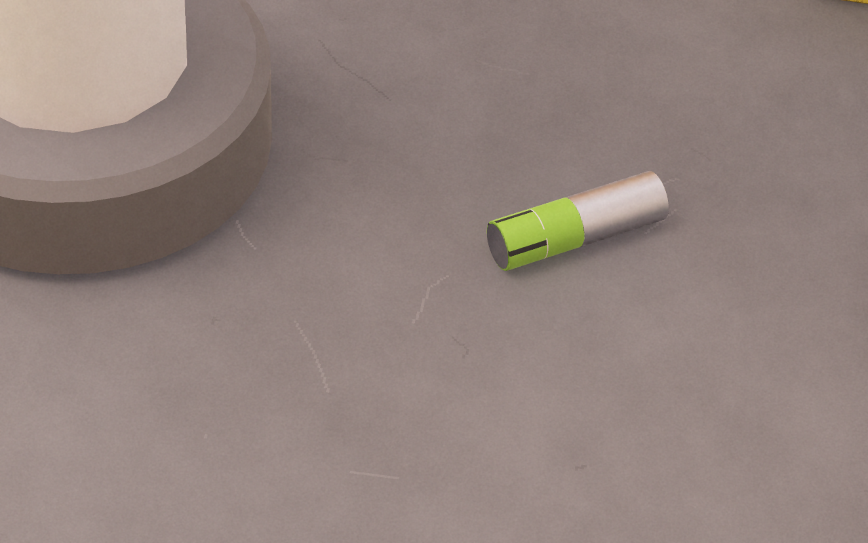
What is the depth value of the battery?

About 73.9 cm

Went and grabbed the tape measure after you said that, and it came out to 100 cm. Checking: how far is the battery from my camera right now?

100 cm

